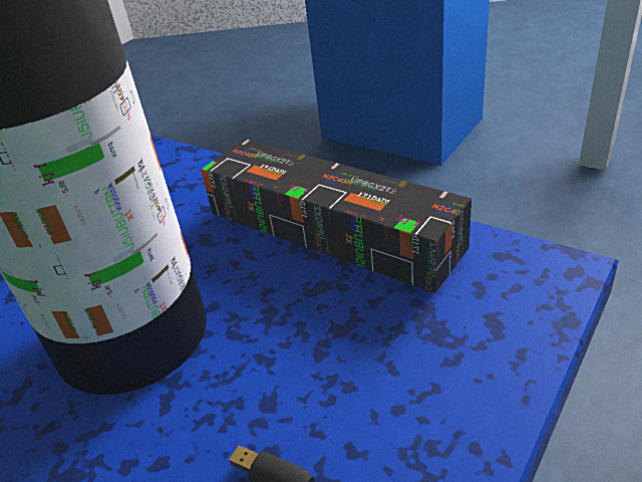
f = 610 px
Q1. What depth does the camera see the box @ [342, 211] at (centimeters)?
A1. 36.3 cm

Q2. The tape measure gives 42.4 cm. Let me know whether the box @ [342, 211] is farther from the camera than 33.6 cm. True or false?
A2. True

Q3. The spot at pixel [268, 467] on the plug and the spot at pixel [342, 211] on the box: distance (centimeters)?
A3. 18.2 cm

